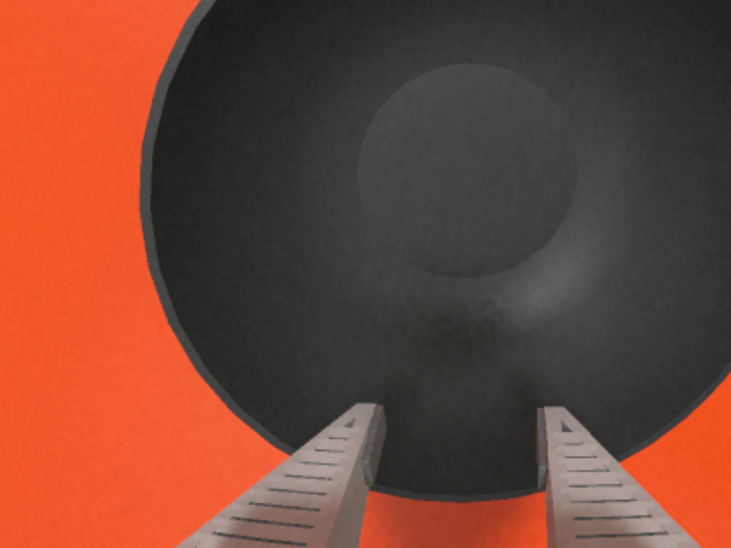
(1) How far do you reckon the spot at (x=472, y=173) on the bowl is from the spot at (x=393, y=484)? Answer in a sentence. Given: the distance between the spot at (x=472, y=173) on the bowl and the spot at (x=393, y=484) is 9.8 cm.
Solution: The 3D distance between the spot at (x=472, y=173) on the bowl and the spot at (x=393, y=484) comes to 9.8 cm.
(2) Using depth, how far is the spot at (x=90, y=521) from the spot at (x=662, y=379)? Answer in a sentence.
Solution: The spot at (x=90, y=521) and the spot at (x=662, y=379) are 25.6 cm apart.
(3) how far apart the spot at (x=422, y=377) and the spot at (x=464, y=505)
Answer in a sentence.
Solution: From the spot at (x=422, y=377) to the spot at (x=464, y=505) it is 8.5 cm.
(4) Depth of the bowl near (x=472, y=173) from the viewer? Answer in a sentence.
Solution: The bowl near (x=472, y=173) has a depth from the camera of 18.7 cm.
